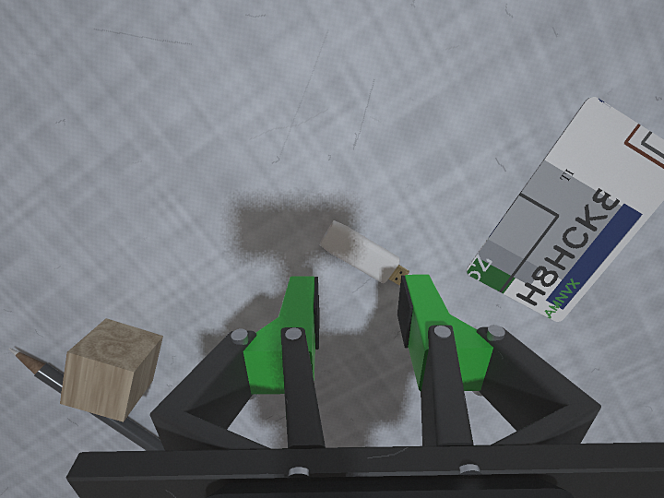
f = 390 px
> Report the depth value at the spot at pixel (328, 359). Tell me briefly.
The spot at pixel (328, 359) has a depth from the camera of 19.6 cm.
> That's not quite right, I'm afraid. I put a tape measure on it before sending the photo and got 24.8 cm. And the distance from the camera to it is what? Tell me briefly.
The distance from the camera to the spot at pixel (328, 359) is 24.8 cm.
